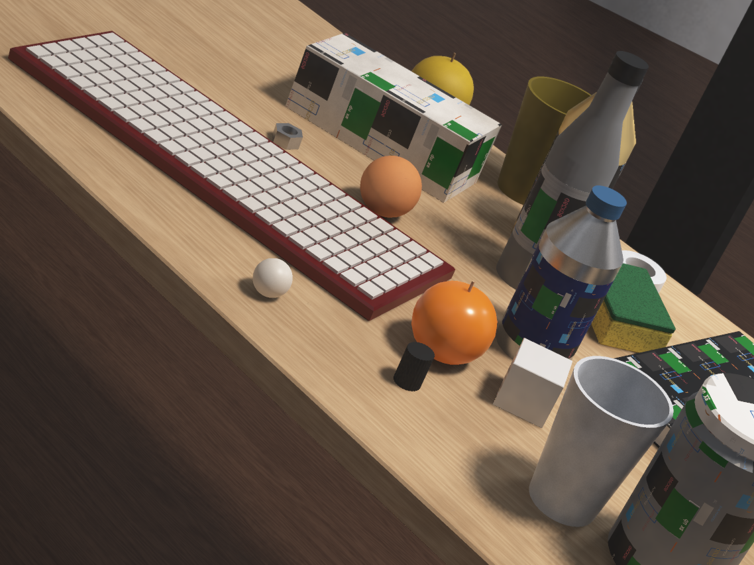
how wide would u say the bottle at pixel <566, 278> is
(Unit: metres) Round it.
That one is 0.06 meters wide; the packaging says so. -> 0.06 meters
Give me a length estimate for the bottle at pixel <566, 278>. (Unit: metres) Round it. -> 0.13 meters
